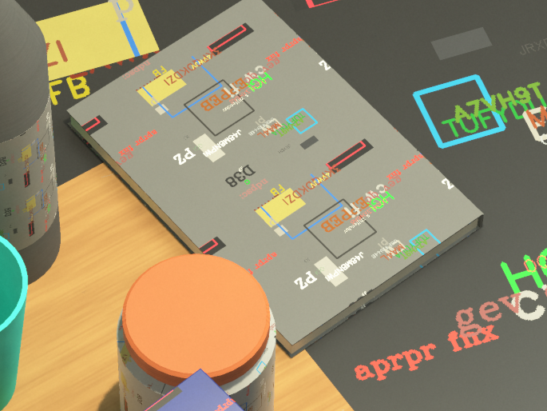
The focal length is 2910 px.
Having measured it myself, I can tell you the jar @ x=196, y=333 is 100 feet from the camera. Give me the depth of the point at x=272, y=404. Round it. roughly 5 feet
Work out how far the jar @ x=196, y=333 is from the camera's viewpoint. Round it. 100 feet can't be right. It looks like about 5 feet.
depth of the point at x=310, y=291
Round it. roughly 6 feet
